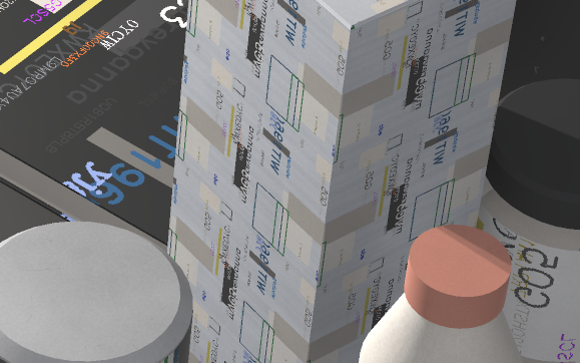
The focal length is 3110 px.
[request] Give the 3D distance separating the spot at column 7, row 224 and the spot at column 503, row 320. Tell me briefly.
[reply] ~25.1 cm
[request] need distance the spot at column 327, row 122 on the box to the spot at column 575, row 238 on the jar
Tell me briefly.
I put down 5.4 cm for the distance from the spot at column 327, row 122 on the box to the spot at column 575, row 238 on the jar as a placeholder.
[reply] Roughly 11.1 cm.
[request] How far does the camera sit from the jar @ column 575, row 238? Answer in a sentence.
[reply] It's 98.9 cm away.
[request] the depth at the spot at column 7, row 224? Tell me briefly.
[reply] 110.4 cm.
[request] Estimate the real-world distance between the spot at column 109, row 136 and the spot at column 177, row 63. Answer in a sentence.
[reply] It's about 4.9 cm.
